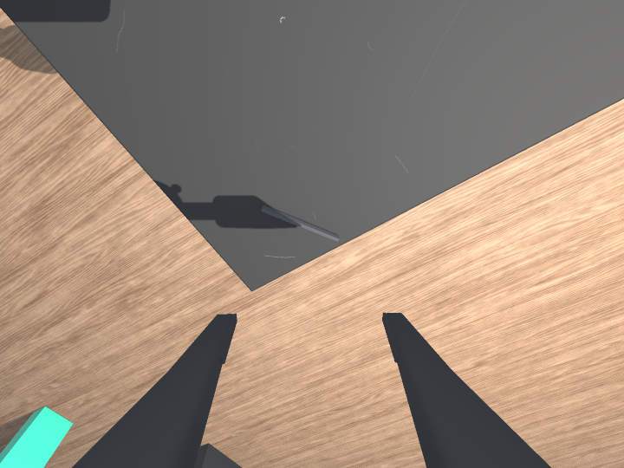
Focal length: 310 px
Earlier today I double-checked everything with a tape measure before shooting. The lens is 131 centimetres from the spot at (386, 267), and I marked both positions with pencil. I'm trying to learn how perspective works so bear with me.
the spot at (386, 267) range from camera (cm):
131
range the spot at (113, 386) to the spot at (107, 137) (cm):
135
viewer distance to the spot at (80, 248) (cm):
126
